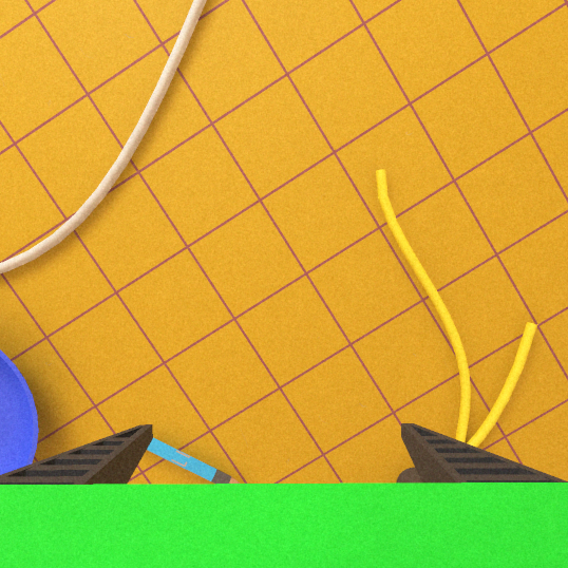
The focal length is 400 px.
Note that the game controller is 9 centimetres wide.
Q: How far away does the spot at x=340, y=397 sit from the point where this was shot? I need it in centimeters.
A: The depth is 26.8 centimeters.
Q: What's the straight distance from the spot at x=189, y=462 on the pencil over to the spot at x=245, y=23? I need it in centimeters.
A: The distance is about 28.1 centimeters.
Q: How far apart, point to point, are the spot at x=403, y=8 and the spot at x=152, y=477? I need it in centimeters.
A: That's roughly 34.4 centimeters.
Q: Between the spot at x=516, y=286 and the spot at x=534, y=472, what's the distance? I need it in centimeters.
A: I'd say 20.5 centimeters.
